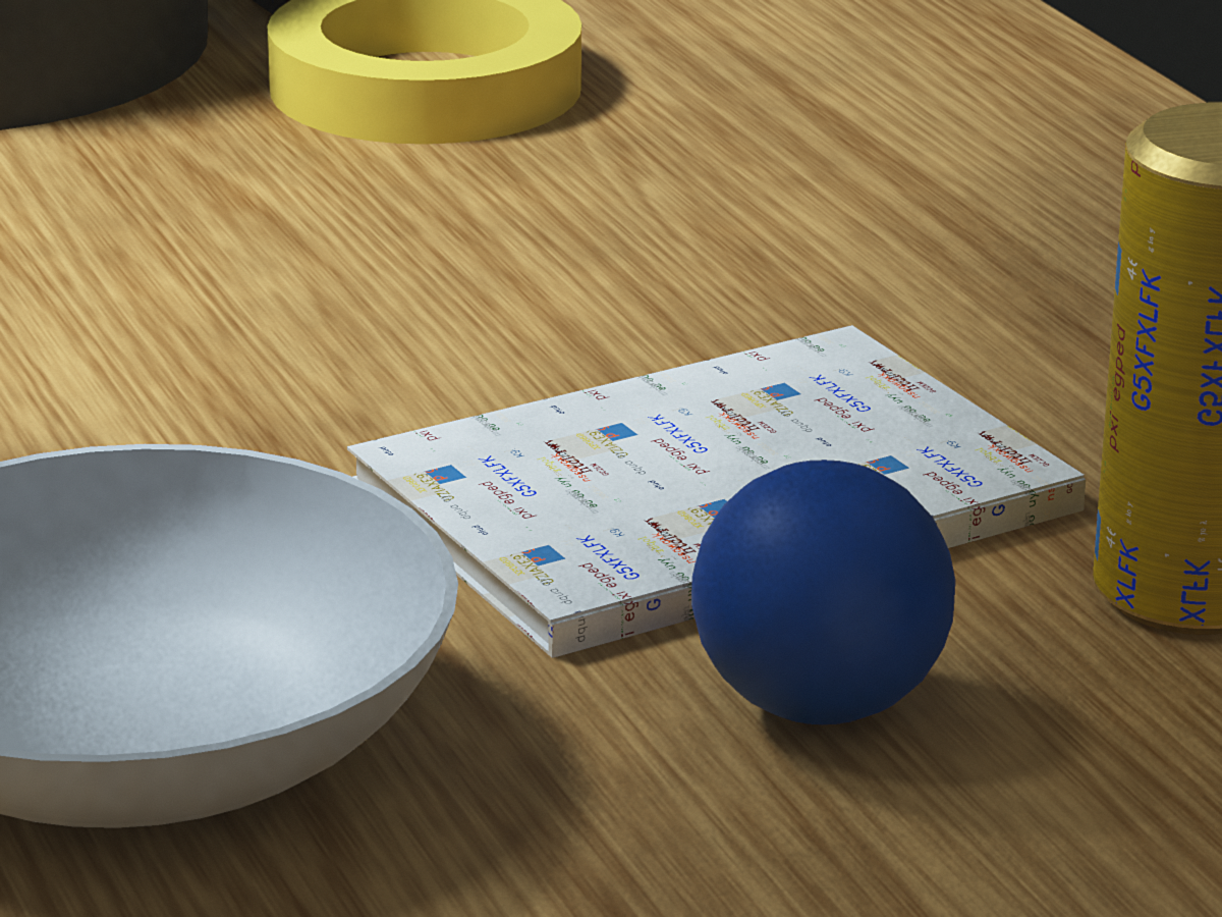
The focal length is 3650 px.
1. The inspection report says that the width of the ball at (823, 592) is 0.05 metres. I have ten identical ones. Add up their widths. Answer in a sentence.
It works out to 0.5 metres.
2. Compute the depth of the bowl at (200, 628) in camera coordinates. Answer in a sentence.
The depth is 0.73 metres.
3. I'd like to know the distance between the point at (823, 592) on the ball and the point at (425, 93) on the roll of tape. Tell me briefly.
0.34 metres
